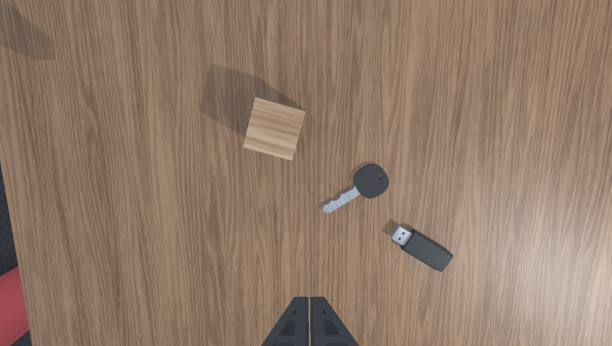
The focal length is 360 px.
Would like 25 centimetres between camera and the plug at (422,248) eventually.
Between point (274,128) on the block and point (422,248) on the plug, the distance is 14.8 centimetres.
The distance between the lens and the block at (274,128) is 24.1 centimetres.
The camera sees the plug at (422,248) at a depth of 28.3 centimetres.
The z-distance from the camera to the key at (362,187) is 28 centimetres.
